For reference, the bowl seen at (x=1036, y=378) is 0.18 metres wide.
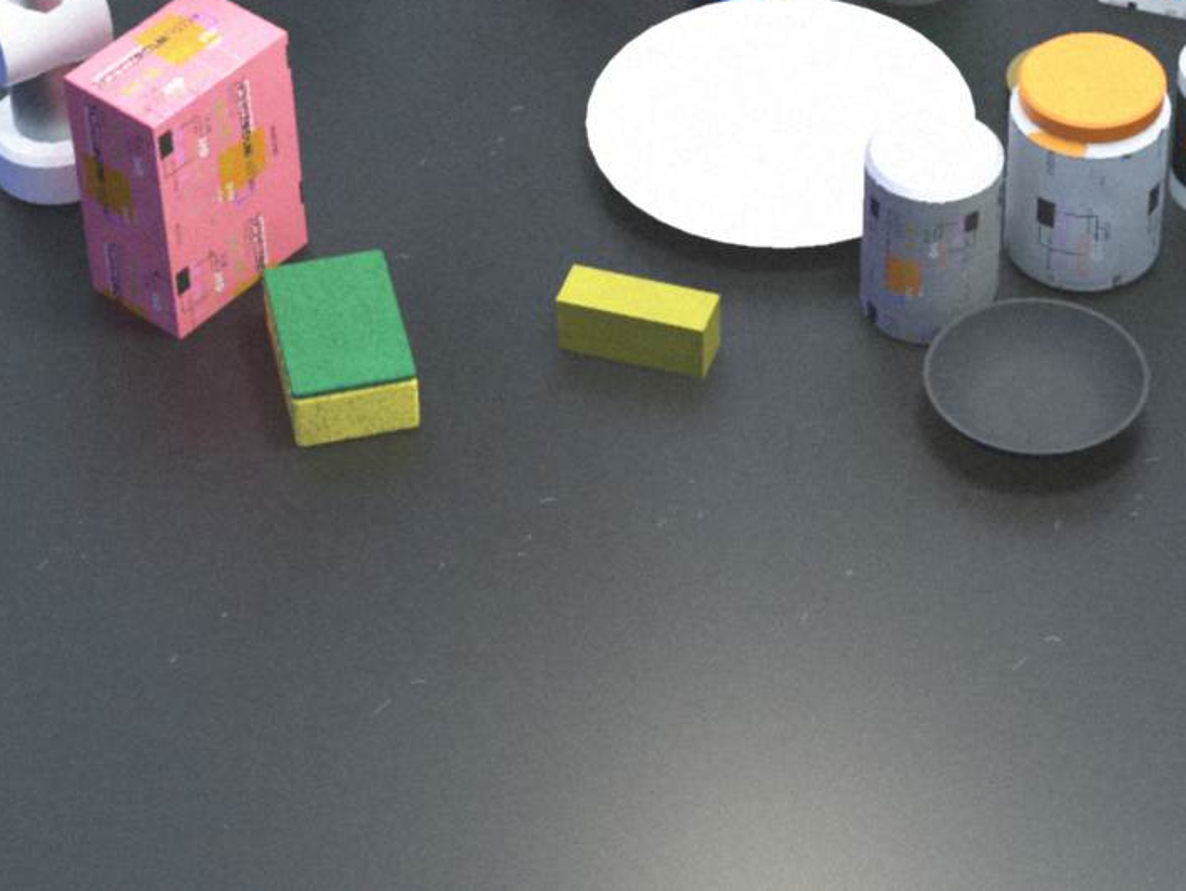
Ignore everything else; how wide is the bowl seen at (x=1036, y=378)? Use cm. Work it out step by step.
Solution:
True size = 18.0 cm (given)
Answer: 18.0 cm
